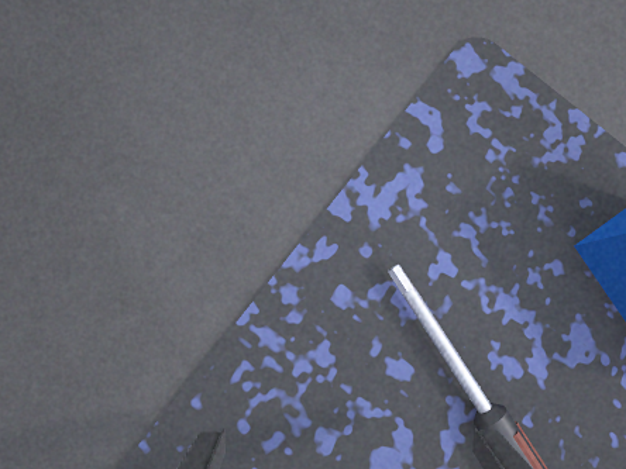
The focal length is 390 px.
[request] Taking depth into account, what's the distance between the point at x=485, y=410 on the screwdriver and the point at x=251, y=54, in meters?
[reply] 0.163 meters
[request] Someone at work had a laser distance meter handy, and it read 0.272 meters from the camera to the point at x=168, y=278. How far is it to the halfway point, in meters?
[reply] 0.136 meters
